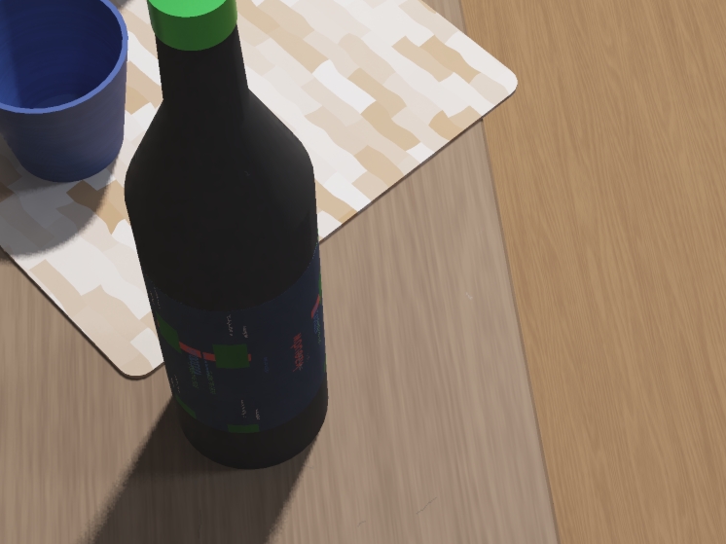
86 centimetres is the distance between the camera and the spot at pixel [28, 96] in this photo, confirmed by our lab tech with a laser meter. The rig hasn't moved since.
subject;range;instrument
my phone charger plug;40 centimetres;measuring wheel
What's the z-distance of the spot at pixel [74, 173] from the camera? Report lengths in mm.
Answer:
Roughly 836 millimetres
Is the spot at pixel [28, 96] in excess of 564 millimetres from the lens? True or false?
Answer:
True
